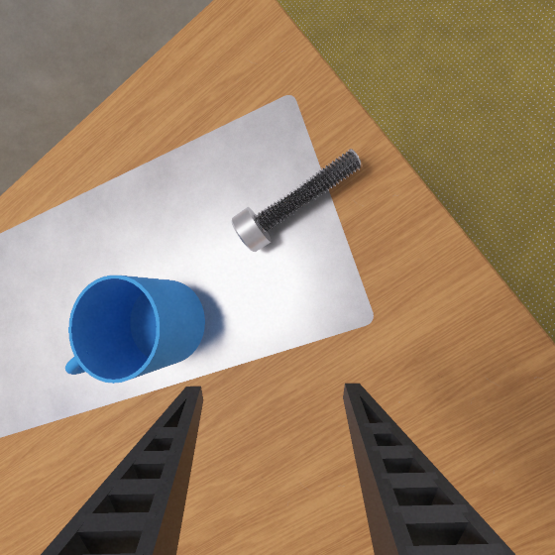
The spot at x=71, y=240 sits 38cm from the camera.
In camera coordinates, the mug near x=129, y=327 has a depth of 34cm.
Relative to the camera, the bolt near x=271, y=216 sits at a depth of 29cm.
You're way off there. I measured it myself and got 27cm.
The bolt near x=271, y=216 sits 27cm from the camera.
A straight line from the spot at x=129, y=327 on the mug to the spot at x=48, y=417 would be 14cm long.
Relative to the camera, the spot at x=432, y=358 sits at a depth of 26cm.
